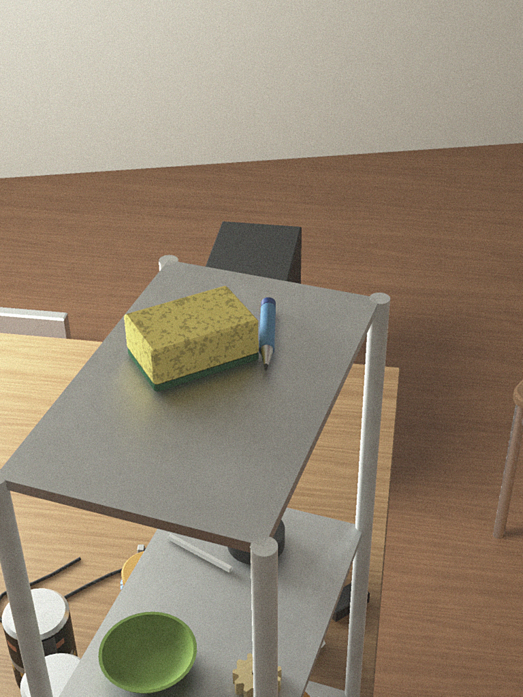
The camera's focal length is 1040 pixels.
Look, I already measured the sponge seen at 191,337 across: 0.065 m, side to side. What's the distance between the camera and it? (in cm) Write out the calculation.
True size = 6.5 cm (your figure)
Opposite edges: (182, 298), (204, 376)
Size in the image = √((204 − 182)² + (376 − 298)²) = 81 px
Depth = focal length × true size ÷ size in the image = 1040 × 6.5 ÷ 81 = 83.5 cm
